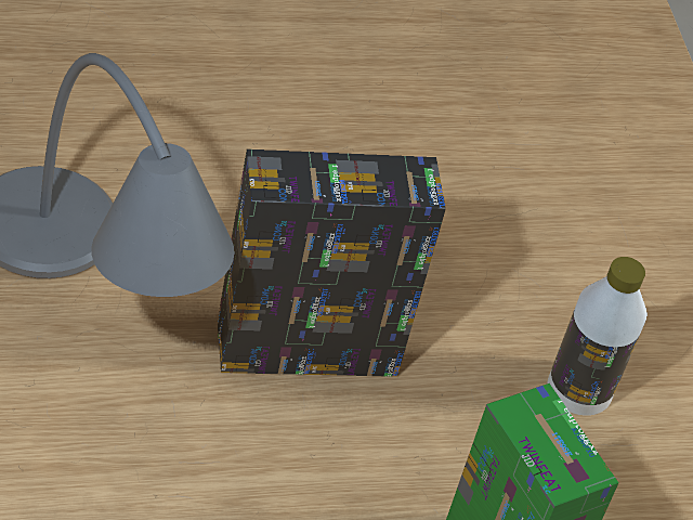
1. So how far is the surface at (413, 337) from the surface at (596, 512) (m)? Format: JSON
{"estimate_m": 0.33}
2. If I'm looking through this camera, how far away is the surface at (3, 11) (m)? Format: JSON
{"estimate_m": 1.93}
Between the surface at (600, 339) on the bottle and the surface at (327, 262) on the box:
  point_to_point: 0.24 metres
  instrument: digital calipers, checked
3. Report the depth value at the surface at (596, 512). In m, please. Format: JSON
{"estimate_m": 1.4}
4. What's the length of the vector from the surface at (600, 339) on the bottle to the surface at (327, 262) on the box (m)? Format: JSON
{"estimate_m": 0.24}
